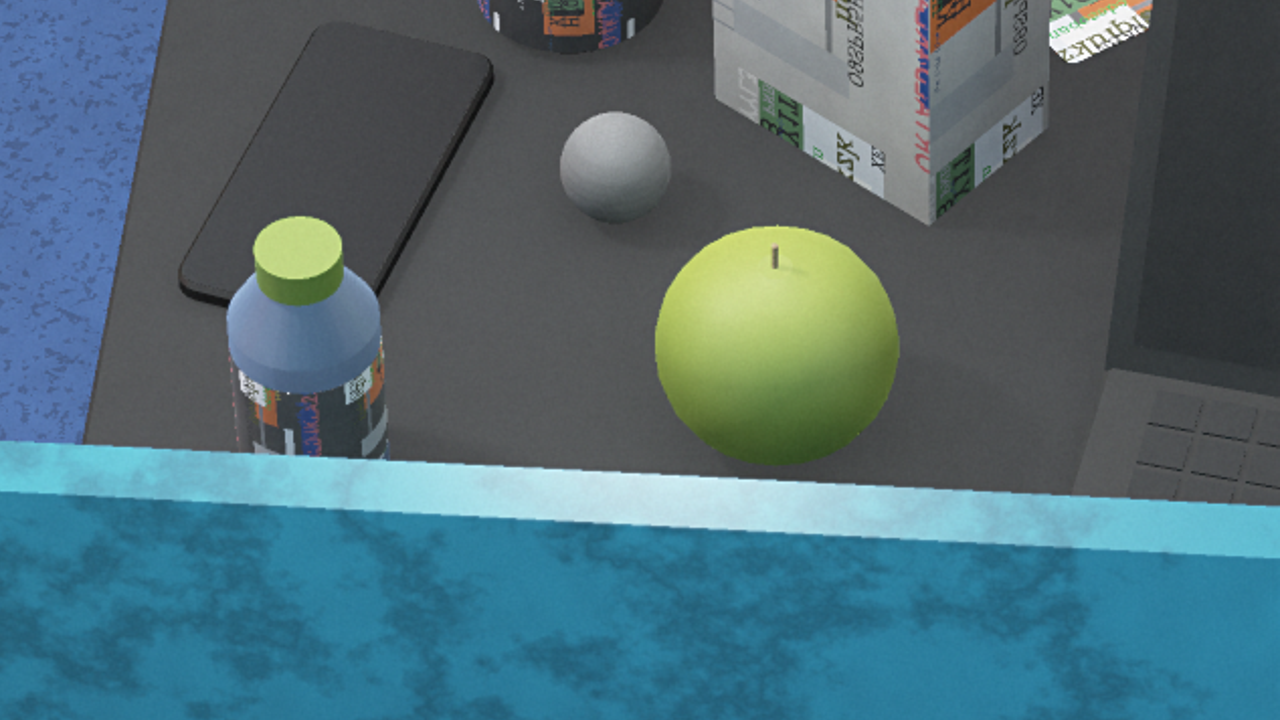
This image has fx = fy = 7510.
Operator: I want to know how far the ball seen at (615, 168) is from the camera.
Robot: 268 cm
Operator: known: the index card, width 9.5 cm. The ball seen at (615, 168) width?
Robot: 4 cm
